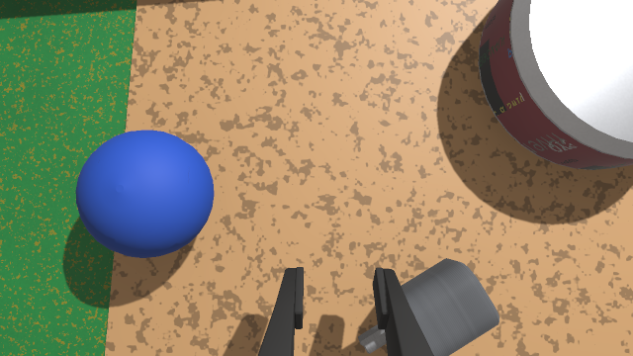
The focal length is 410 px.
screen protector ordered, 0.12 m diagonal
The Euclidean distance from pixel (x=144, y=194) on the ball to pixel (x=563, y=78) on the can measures 0.13 m.
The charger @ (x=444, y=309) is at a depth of 0.13 m.
